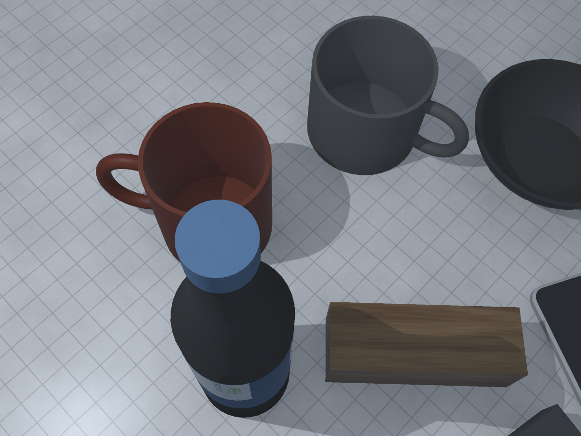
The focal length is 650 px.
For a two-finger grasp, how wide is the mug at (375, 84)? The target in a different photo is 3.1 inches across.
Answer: About 3.7 inches.
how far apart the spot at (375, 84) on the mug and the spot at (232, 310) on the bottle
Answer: It's about 12.8 inches.
